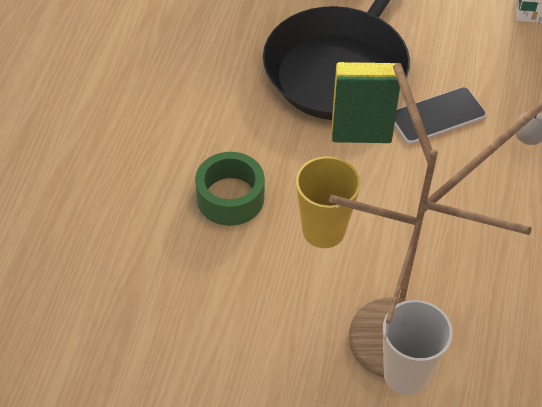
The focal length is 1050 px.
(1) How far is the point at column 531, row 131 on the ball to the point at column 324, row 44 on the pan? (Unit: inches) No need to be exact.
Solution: approx. 25 in
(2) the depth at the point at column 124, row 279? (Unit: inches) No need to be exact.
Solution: approx. 59 in
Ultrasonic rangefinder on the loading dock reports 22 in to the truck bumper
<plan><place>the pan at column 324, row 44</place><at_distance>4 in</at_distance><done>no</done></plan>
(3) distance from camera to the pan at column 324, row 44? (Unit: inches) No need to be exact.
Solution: approx. 70 in
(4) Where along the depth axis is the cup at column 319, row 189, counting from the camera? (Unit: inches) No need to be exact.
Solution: approx. 50 in
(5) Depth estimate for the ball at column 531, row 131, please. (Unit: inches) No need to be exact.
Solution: approx. 48 in
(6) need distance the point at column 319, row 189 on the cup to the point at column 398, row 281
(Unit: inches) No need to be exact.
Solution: approx. 7 in
